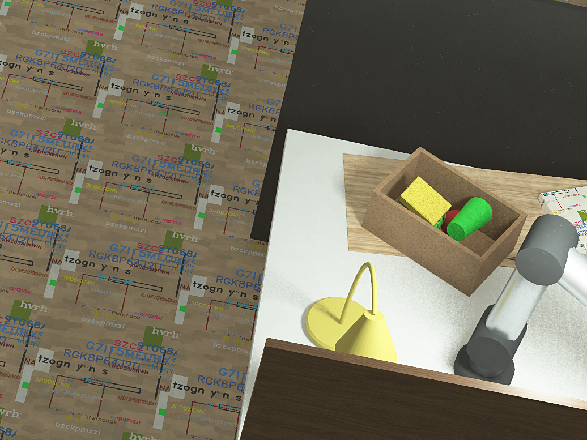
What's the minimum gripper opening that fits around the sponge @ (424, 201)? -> About 0.07 metres.
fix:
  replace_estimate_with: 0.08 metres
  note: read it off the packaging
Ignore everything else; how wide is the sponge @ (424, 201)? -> 0.08 metres.
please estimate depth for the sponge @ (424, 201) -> About 4.59 metres.
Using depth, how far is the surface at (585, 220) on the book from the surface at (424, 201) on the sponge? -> About 0.49 metres.
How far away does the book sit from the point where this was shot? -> About 4.82 metres.
